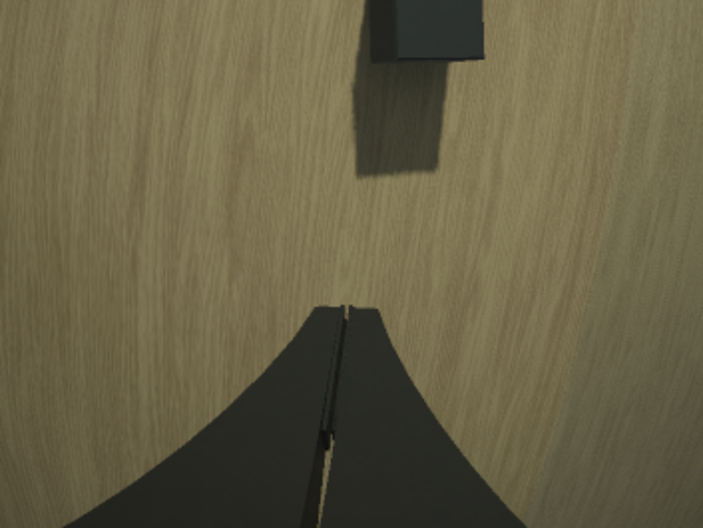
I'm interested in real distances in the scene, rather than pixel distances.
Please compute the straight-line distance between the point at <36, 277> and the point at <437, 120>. 290 millimetres
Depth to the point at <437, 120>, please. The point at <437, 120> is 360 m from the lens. I think there's been a mix-up: it looks like 358 millimetres, not 360 m.
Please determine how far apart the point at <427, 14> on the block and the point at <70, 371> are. 332 millimetres
